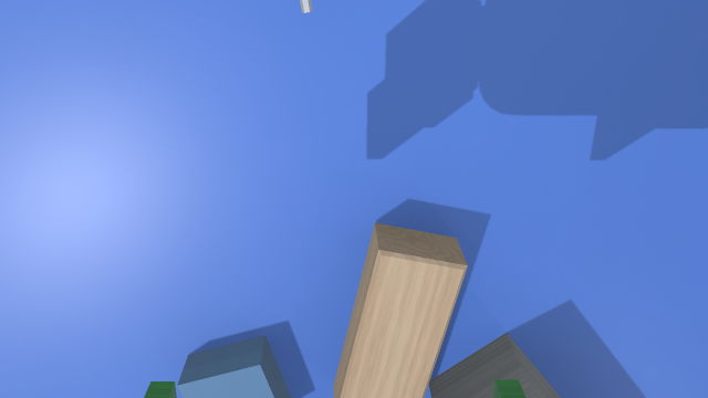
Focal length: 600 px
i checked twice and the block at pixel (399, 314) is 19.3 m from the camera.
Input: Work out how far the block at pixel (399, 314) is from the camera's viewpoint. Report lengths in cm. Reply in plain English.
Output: I think there's been a mix-up: it looks like 19.3 cm, not 19.3 m.
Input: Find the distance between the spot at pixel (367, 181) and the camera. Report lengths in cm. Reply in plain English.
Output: It's roughly 19.8 cm from the lens.
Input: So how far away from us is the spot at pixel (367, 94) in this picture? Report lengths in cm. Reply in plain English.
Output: Approximately 18.7 cm.
